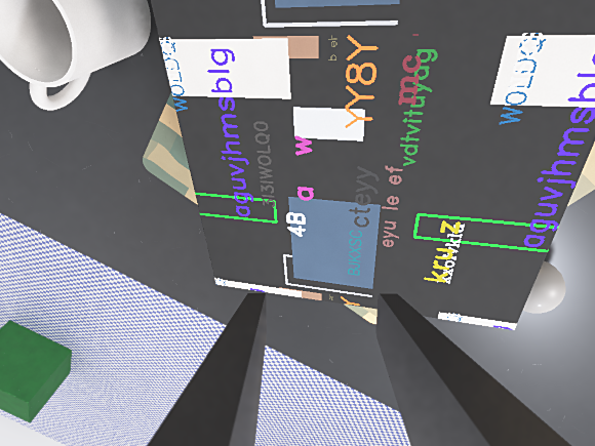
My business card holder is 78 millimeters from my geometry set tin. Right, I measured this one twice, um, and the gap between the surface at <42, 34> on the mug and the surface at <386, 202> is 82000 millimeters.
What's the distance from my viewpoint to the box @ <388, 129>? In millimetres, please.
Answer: 201 millimeters
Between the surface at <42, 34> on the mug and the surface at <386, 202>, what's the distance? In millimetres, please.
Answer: I think there's been a mix-up: it looks like 261 millimeters, not 82000 millimeters.
